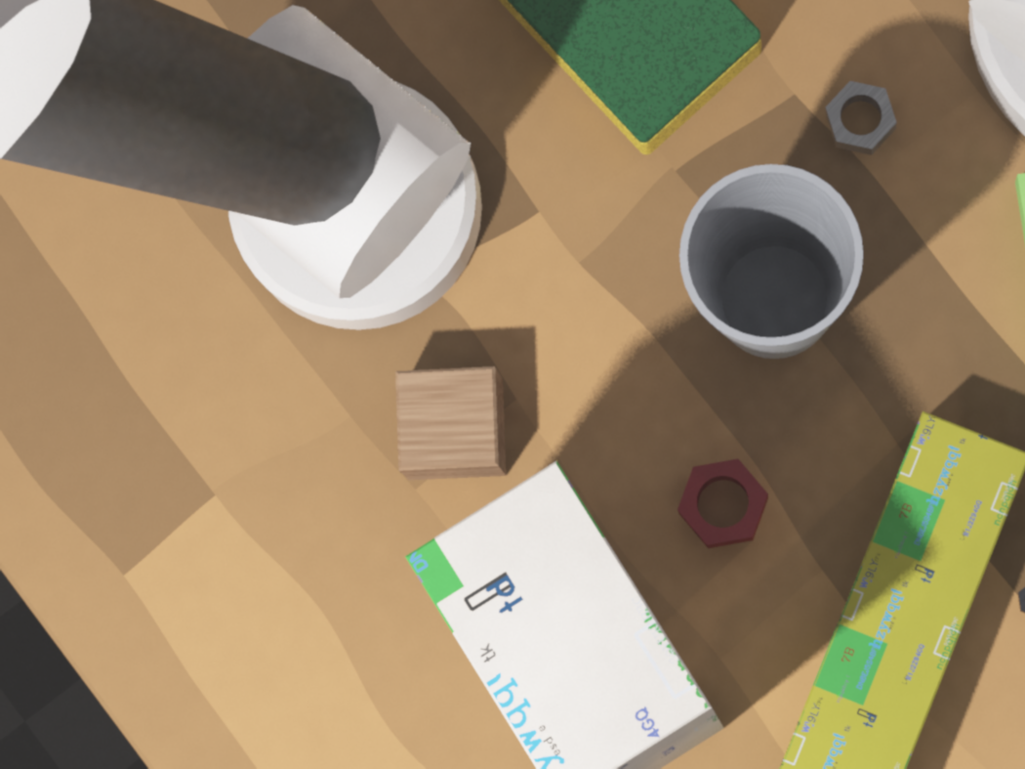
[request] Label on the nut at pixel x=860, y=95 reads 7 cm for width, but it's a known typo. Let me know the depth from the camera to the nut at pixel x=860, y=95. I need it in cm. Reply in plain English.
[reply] The z-distance from the camera to the nut at pixel x=860, y=95 is 156 cm.
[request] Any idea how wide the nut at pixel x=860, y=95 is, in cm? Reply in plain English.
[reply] The physical width of the nut at pixel x=860, y=95 comes out to 3 cm.
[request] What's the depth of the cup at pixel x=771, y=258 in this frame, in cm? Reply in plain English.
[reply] Measured from the camera, the cup at pixel x=771, y=258 is 156 cm away.
